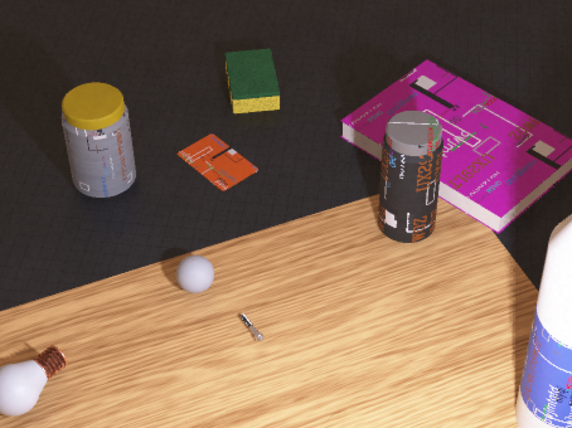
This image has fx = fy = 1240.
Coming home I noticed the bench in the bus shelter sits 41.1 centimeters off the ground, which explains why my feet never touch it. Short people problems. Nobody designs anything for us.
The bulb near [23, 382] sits 115.9 centimeters from the camera.
